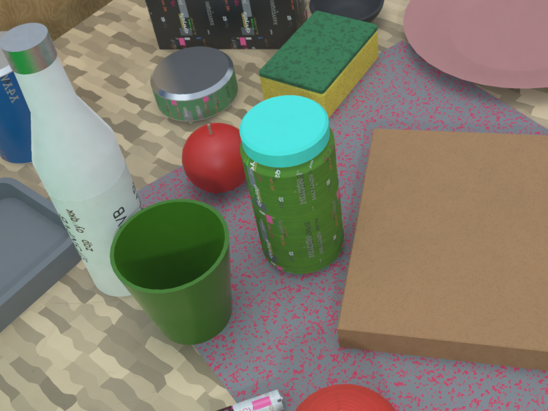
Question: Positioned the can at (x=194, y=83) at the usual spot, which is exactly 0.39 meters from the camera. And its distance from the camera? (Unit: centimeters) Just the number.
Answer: 39

